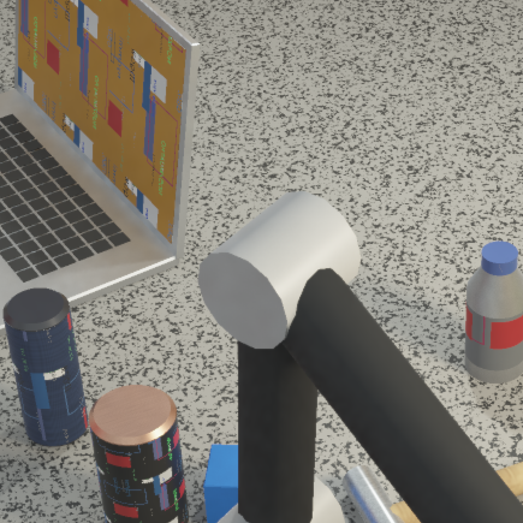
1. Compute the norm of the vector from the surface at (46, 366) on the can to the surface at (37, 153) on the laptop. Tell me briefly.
approx 0.43 m
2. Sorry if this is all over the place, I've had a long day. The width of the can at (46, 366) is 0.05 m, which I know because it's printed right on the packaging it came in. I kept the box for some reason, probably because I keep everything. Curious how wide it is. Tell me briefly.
From what you told me, 0.05 m.
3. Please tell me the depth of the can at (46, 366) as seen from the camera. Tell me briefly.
The depth is 1.37 m.
